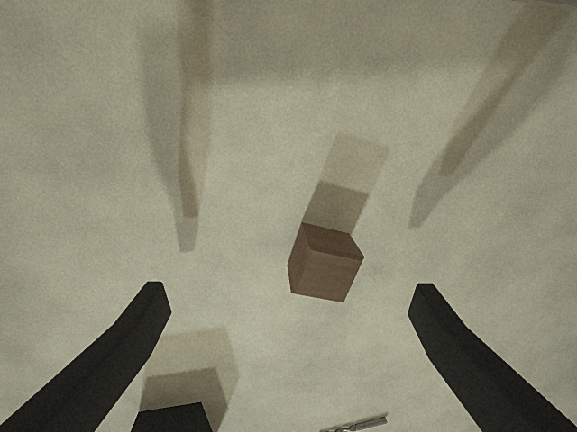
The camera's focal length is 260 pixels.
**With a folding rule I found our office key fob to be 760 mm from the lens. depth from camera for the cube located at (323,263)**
110 mm

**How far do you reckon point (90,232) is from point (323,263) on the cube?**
108 mm

